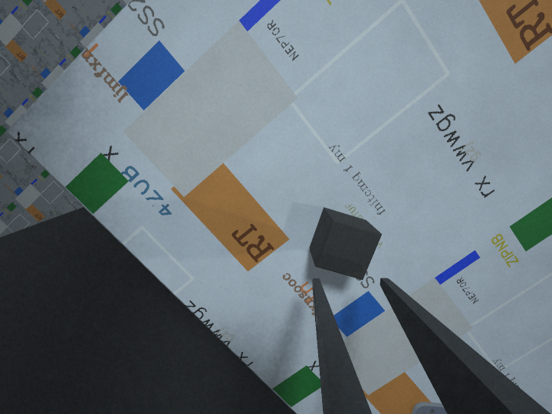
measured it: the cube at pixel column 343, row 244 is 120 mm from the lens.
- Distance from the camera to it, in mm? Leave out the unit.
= 120
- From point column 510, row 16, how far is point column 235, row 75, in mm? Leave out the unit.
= 120
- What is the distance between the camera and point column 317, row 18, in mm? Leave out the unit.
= 119
